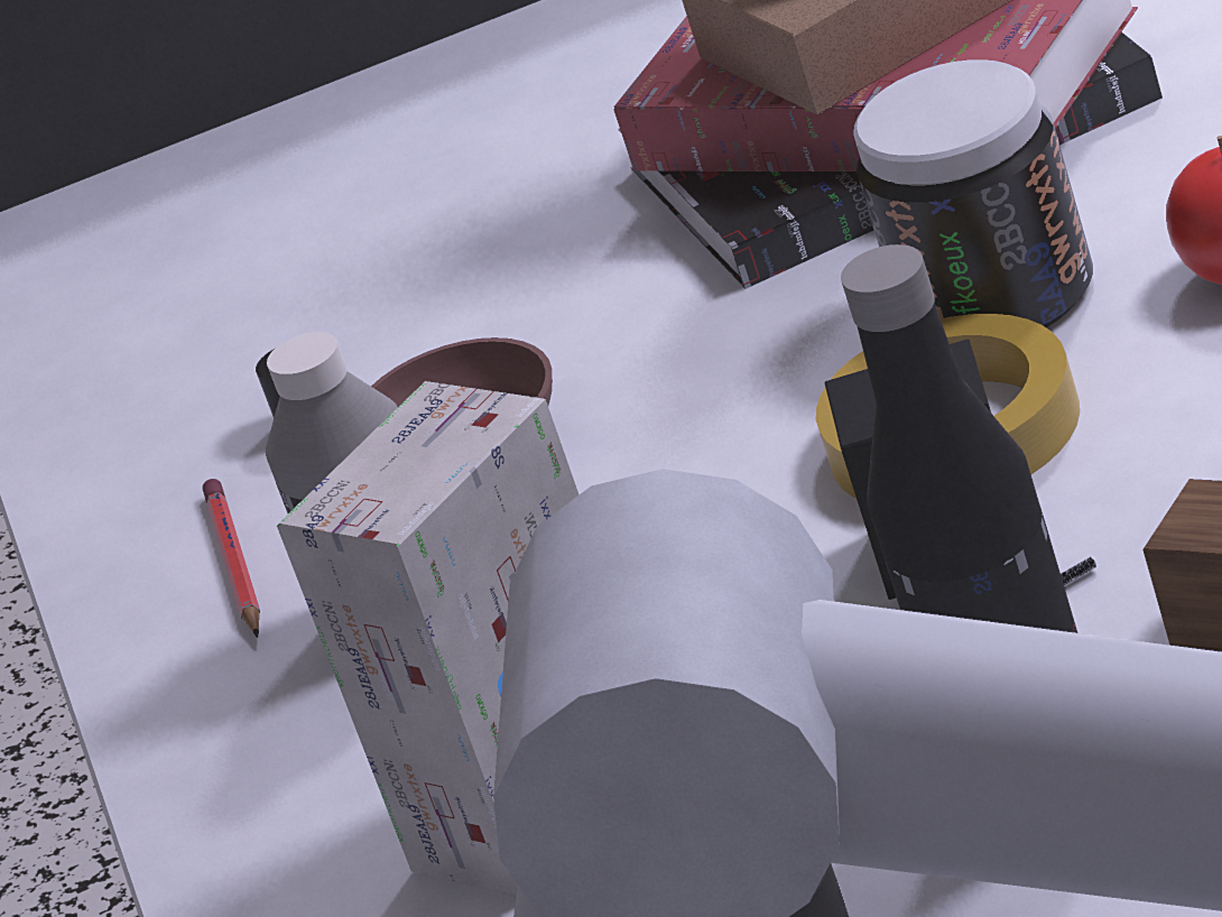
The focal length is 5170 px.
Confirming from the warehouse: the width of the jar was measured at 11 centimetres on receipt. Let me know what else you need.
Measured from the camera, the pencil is 287 centimetres away.
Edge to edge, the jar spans 11 centimetres.
